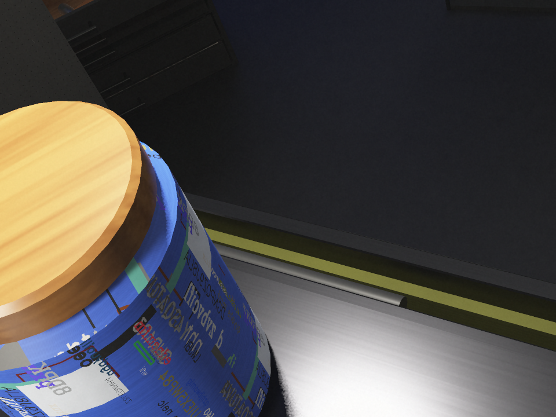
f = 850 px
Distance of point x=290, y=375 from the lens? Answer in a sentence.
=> The camera sees point x=290, y=375 at a depth of 31.5 cm.
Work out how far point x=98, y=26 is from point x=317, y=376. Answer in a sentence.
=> Measured in 3D, the distance from point x=98, y=26 to point x=317, y=376 is 170.7 cm.
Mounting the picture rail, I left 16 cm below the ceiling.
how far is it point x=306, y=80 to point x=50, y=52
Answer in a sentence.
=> Measured point to point, point x=306, y=80 and point x=50, y=52 are 128.1 cm apart.
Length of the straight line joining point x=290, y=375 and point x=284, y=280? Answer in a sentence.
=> A straight line from point x=290, y=375 to point x=284, y=280 would be 5.5 cm long.
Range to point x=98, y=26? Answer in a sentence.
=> Along the camera's viewing axis, point x=98, y=26 is 189.8 cm out.
